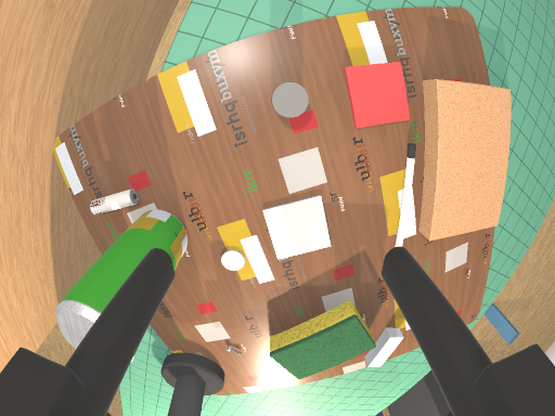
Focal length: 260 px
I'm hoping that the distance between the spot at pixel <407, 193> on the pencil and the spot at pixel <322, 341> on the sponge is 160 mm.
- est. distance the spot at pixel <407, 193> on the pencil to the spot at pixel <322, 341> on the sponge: 172 mm.
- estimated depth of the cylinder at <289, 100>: 161 mm.
